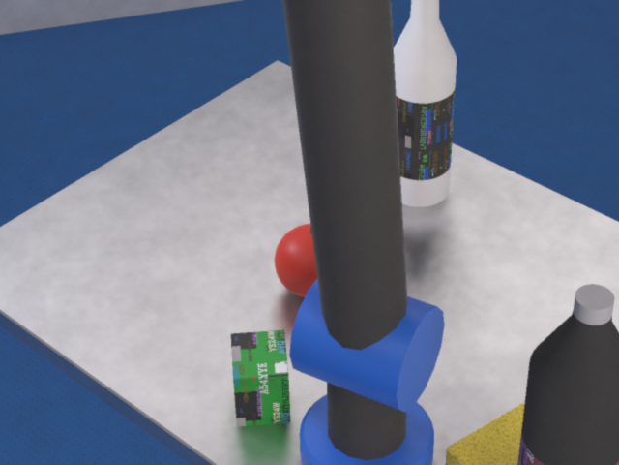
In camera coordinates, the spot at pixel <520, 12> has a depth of 376.9 cm.
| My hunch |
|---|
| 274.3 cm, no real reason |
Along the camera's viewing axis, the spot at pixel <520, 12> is 376.9 cm out.
